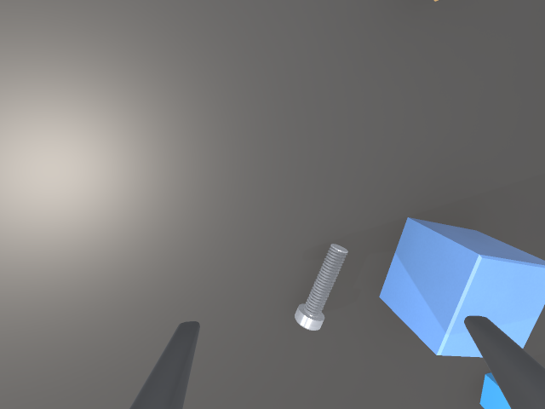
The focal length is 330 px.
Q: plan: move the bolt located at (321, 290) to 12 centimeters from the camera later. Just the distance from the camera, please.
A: Close to 13.9 centimeters.
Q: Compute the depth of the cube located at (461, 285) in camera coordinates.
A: 11.7 centimeters.
